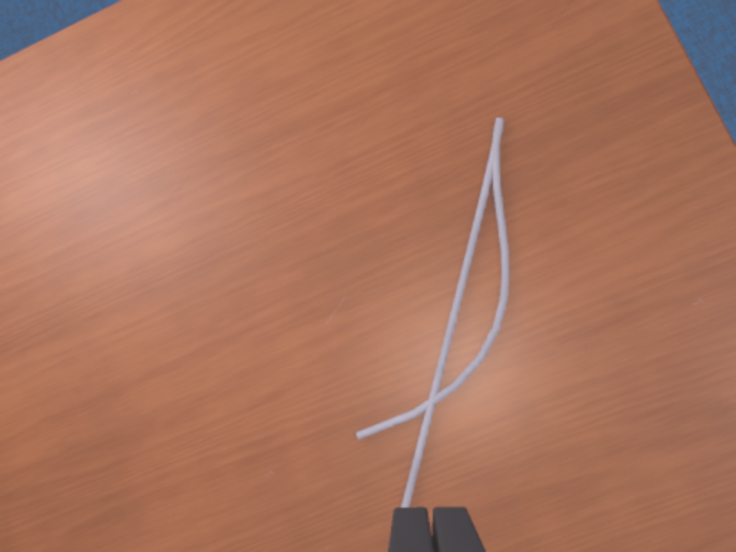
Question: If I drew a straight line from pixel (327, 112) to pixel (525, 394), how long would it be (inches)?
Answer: The distance is about 8.5 in.

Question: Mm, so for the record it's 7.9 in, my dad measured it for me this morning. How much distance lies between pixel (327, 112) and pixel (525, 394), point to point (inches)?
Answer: Straight line: 7.9 in.

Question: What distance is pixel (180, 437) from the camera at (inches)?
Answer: 15.3 in from the camera.

